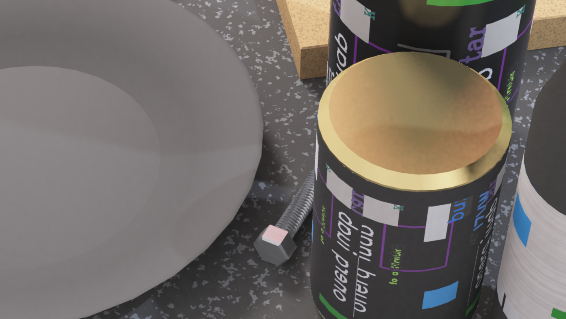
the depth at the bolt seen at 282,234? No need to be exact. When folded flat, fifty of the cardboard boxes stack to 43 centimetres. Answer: It's 60 centimetres away.
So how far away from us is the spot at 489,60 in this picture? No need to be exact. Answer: Roughly 57 centimetres from the viewpoint.
